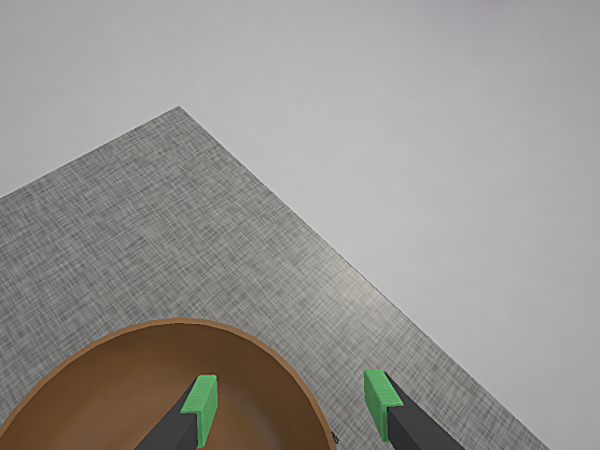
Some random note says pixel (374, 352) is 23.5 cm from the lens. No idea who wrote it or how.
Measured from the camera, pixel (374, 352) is 25 cm away.
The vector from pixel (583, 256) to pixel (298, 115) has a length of 127.2 cm.
